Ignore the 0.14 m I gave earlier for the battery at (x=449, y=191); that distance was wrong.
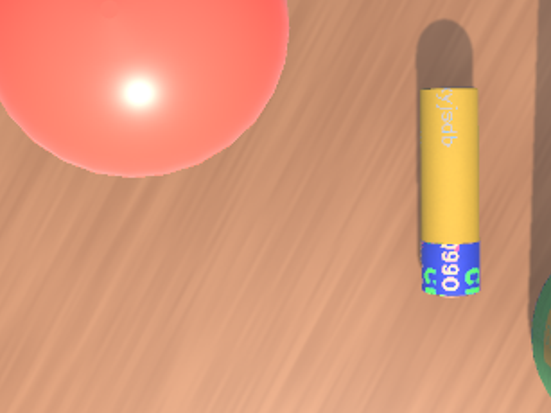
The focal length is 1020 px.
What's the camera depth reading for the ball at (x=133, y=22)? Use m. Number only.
0.189

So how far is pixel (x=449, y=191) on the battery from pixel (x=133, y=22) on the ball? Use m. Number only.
0.092

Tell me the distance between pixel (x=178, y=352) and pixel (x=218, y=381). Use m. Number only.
0.012

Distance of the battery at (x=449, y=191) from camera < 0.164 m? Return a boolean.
false

